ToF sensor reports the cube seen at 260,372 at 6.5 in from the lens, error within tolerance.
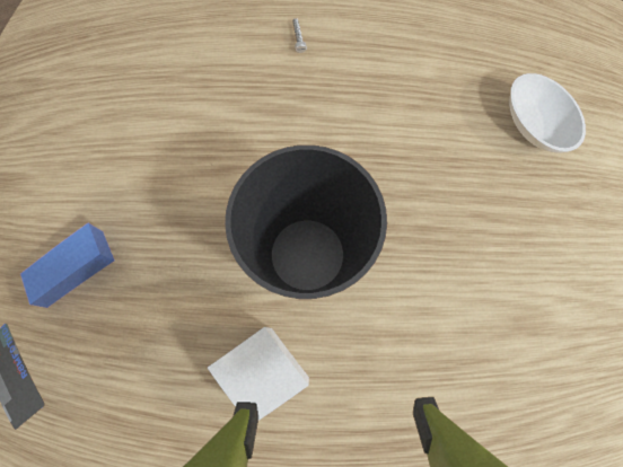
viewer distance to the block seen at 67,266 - 7.6 in
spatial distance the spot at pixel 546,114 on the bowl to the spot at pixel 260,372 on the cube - 10.7 in
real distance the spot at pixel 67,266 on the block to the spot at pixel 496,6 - 16.2 in
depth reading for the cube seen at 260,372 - 6.5 in
